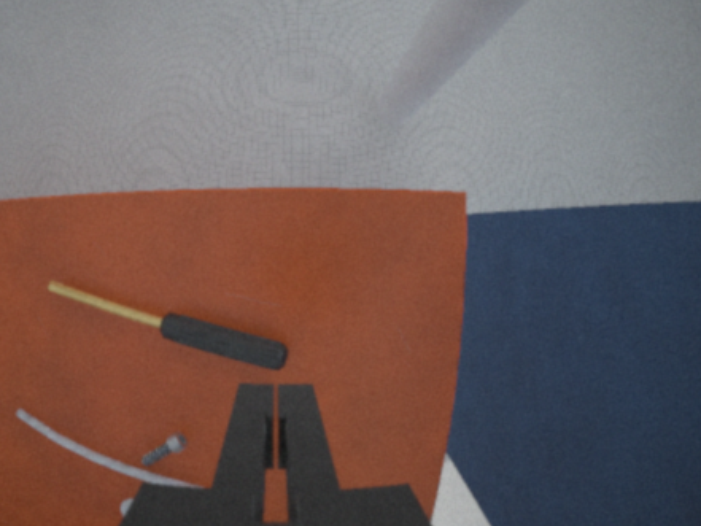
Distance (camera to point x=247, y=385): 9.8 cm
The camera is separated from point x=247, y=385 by 9.8 cm.
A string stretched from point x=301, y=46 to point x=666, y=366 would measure 75.3 cm.
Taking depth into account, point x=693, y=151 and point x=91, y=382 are 137.4 cm apart.
